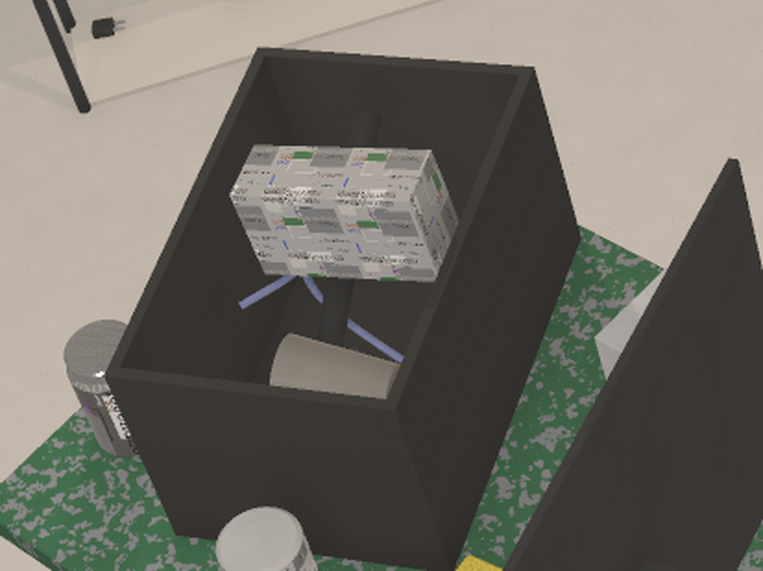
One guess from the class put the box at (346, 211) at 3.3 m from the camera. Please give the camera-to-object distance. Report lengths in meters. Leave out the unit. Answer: 2.9
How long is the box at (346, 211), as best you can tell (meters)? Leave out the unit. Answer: 0.2
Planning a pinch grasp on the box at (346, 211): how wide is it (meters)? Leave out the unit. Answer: 0.1
